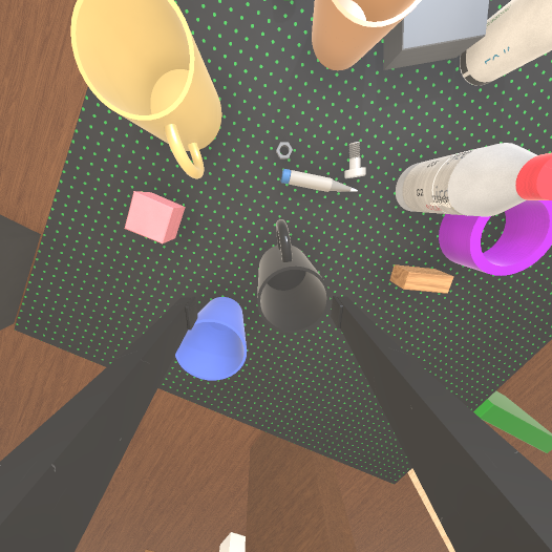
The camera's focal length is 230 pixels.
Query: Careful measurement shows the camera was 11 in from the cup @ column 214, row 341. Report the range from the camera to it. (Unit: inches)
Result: 11 in
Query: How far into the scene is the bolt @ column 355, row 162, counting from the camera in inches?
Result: 9.2 in
